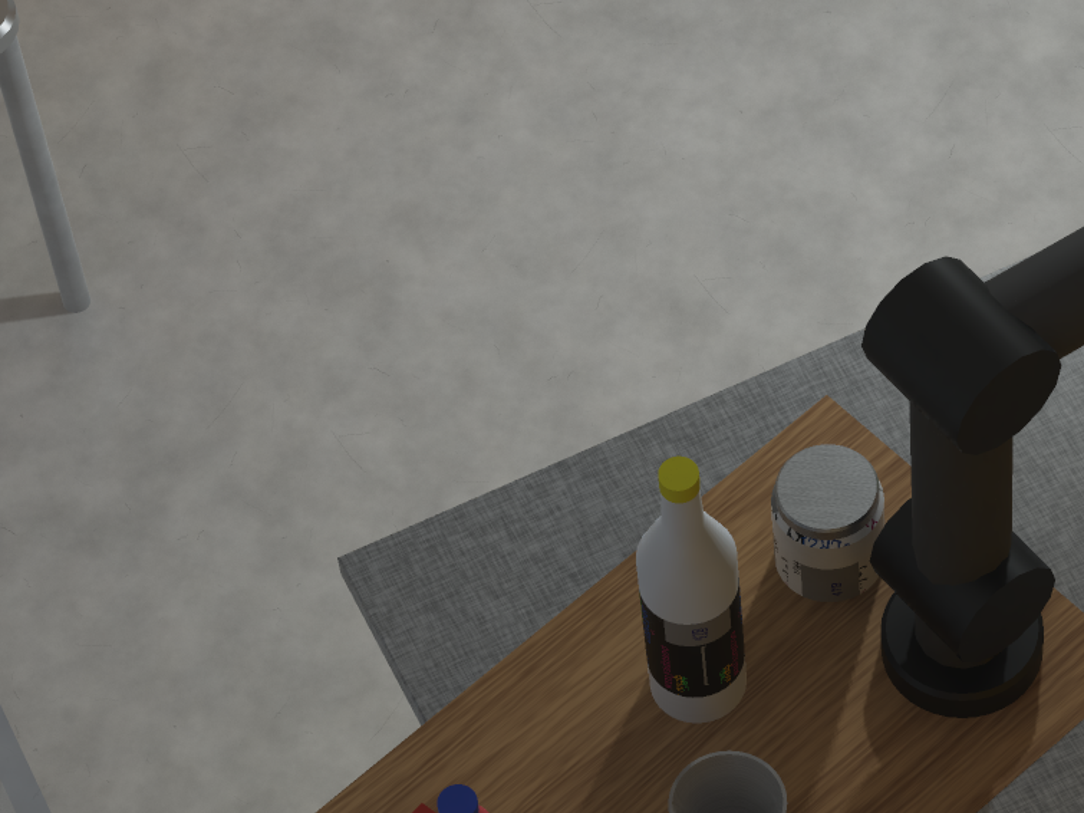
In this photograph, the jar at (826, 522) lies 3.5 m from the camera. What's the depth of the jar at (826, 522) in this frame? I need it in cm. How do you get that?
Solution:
Distance = 350.0 cm (as stated)
No estimate is needed, so the answer is 350.0 cm.
